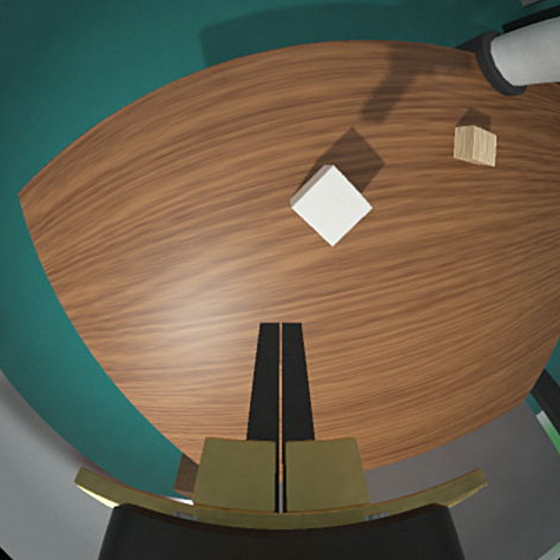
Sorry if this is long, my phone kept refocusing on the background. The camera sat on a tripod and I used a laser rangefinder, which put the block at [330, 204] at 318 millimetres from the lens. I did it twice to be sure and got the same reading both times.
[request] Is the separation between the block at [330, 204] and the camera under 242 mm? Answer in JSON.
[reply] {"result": false}
